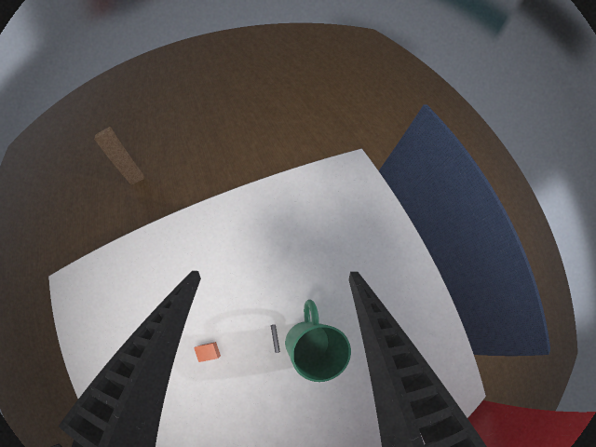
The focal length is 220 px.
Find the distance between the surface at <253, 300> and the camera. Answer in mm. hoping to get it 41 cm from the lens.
364mm.

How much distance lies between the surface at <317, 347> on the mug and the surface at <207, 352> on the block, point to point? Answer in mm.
187mm.

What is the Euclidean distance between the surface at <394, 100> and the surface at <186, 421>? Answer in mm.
3100mm.

